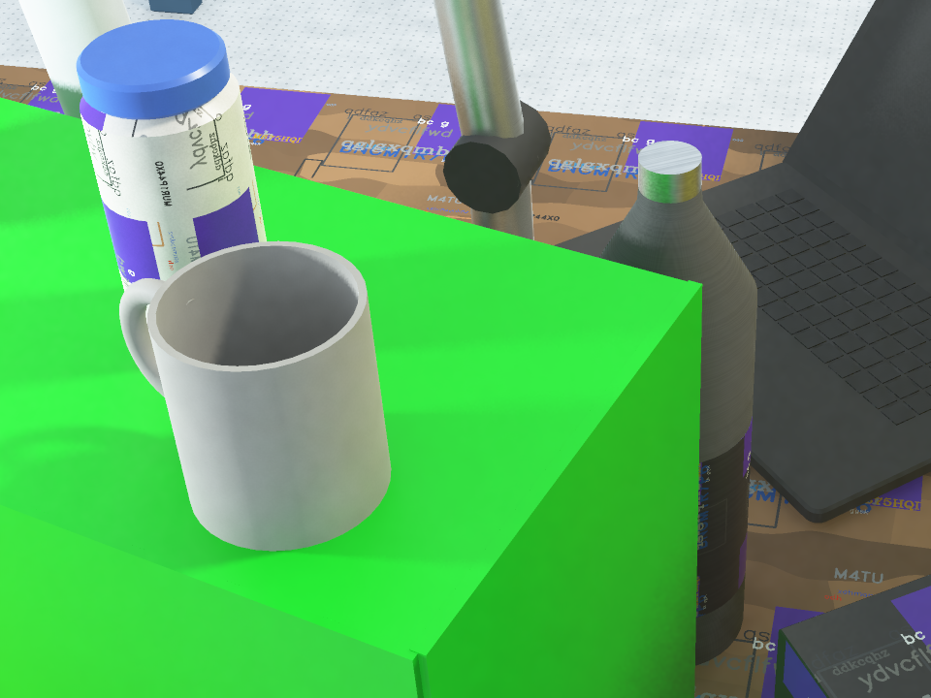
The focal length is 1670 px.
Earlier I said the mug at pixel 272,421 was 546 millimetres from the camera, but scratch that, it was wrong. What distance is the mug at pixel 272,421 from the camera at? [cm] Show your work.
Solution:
True span ~ 11.5 cm
Edges: (222, 249), (328, 539)
Span in pixels = sqrt((328 - 222)**2 + (539 - 249)**2) = 309 px
Depth = focal length * true span / span in pixels = 1670 * 11.5 / 309 = 62.2 cm
